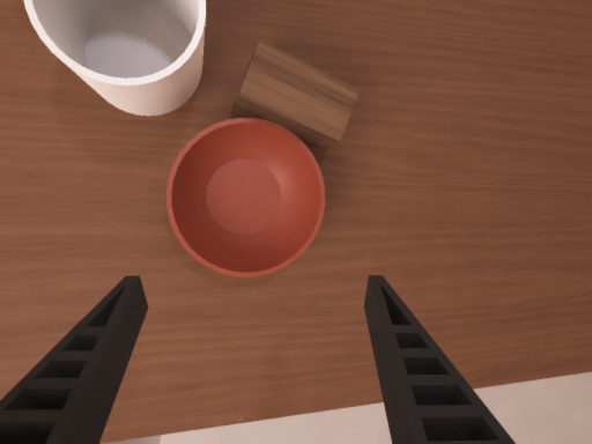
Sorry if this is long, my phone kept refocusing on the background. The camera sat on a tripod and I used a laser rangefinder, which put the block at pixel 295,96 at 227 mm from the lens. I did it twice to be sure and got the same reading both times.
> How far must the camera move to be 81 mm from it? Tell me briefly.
Going by the figure you gave, it's 146 mm.
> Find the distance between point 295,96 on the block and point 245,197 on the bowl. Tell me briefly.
It comes to 80 mm.
